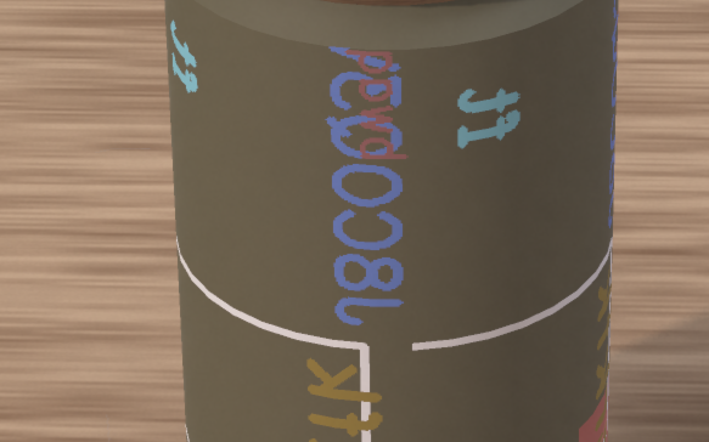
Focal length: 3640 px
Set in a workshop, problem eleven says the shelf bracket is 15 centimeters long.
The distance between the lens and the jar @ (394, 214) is 57.4 centimeters.
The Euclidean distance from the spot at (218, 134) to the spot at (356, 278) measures 3.2 centimeters.
